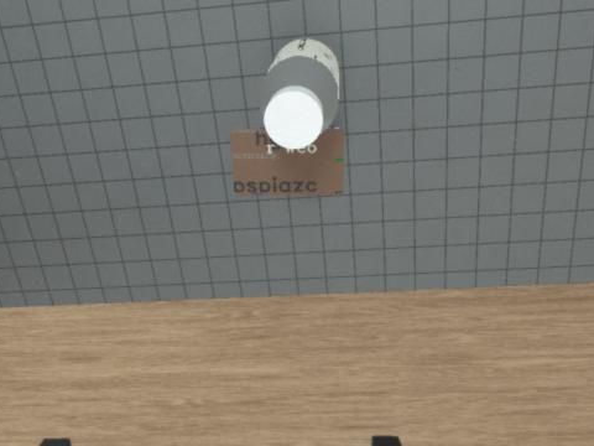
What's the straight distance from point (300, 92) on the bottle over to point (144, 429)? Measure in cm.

145

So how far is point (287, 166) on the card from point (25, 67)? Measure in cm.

21

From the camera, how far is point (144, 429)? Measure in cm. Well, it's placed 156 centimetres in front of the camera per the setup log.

156

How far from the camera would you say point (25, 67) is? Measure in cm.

44

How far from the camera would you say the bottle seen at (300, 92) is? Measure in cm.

30

